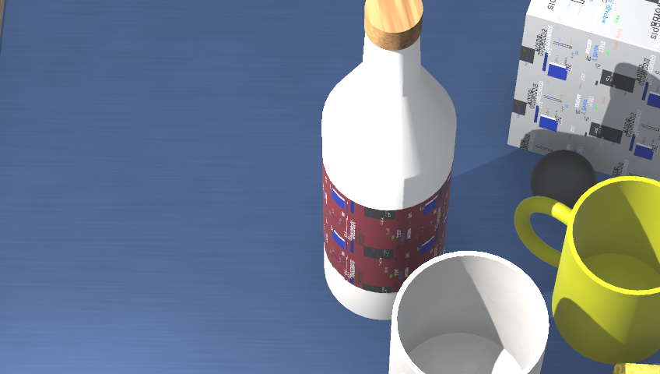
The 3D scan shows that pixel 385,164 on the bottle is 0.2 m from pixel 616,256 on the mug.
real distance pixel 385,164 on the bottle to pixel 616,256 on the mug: 0.2 m
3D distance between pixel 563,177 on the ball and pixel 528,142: 0.04 m
